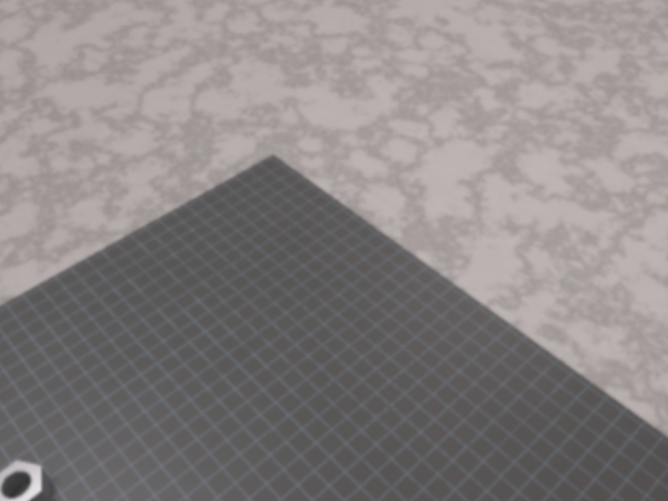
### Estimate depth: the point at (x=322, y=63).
About 261.4 centimetres from the camera.

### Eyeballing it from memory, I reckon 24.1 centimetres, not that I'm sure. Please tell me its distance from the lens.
Its depth is about 261.4 centimetres.

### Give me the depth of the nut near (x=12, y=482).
That's 41.8 centimetres.

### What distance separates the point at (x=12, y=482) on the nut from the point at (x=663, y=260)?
It comes to 185.2 centimetres.

